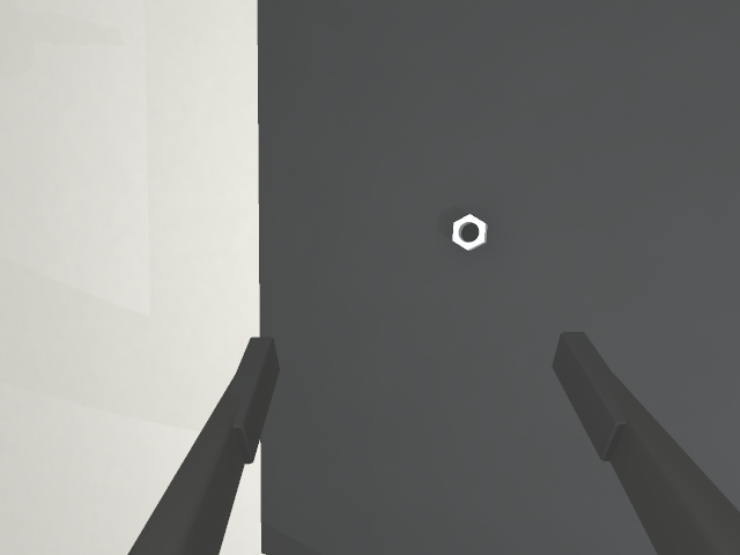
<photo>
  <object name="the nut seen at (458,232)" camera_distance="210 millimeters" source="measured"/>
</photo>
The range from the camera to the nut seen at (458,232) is 210 millimeters.
